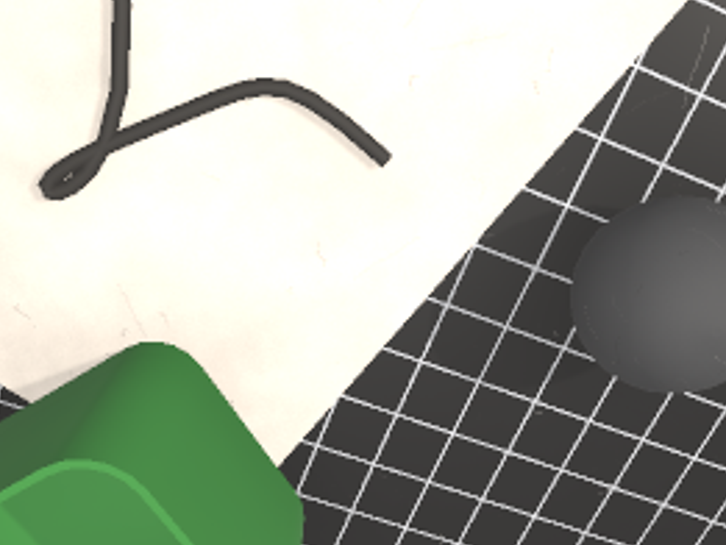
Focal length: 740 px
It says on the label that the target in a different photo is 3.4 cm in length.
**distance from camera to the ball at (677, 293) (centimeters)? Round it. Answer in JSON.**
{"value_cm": 22}

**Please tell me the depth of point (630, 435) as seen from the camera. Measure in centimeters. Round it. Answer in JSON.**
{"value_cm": 31}

